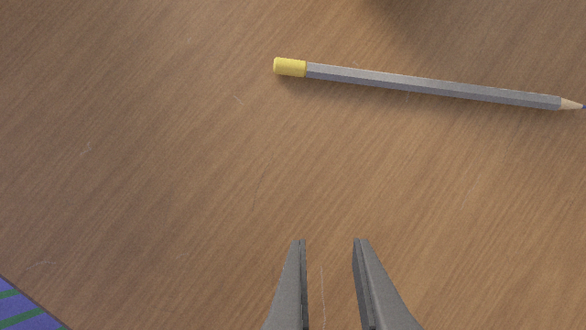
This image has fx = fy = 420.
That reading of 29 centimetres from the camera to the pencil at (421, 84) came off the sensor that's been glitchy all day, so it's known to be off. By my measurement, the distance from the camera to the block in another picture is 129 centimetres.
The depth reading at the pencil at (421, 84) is 19 centimetres.
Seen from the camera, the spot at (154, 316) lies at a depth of 17 centimetres.
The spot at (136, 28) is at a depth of 19 centimetres.
